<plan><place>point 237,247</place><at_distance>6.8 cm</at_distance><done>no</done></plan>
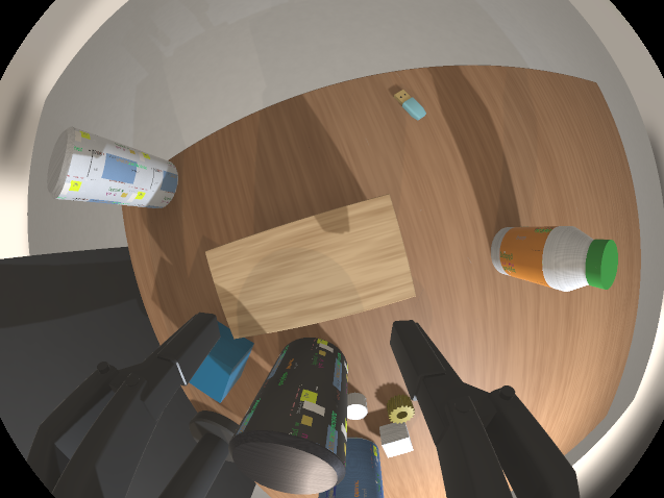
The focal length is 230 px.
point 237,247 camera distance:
12 cm
